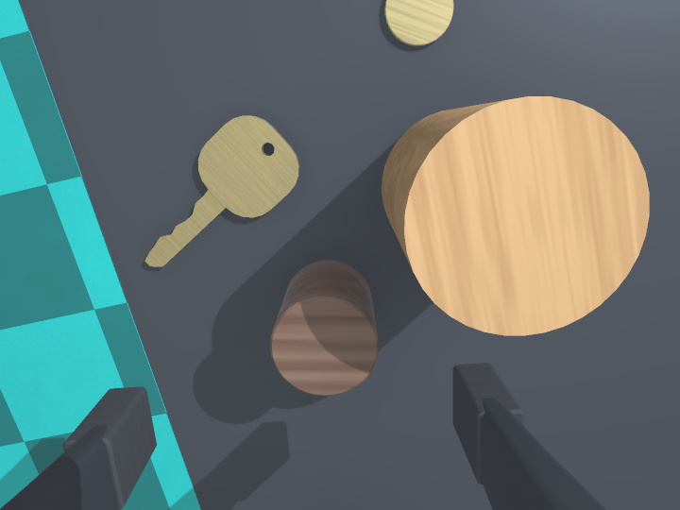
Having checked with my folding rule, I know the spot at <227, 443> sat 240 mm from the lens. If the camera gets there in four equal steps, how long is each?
60 mm

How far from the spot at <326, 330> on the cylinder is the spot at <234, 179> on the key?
about 77 mm

